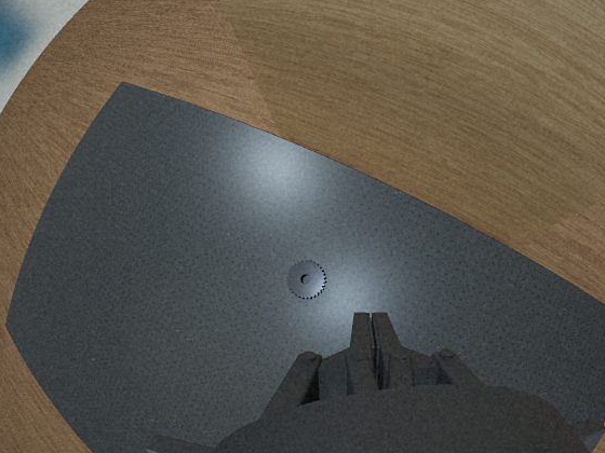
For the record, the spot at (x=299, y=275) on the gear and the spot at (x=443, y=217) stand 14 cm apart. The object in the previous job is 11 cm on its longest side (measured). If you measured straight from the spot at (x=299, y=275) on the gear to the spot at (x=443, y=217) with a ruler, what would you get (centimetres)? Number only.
14

